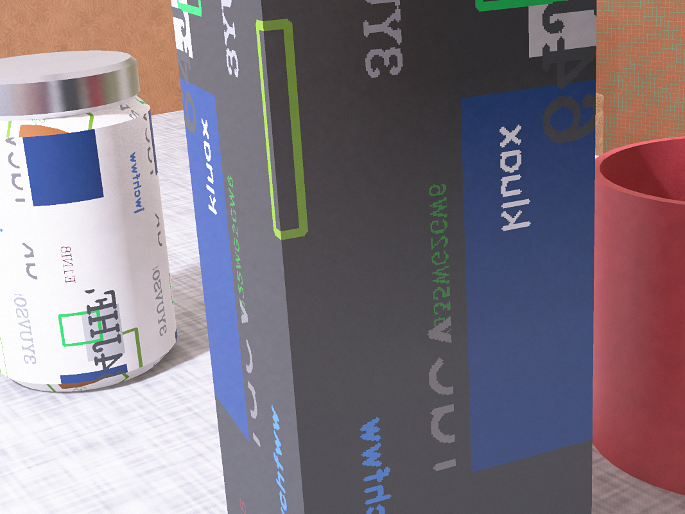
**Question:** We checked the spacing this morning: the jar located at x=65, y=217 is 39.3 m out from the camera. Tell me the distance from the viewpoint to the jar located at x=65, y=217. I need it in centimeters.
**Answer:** About 39.3 centimetres, going by the photo. Is 39.3 m a typo?

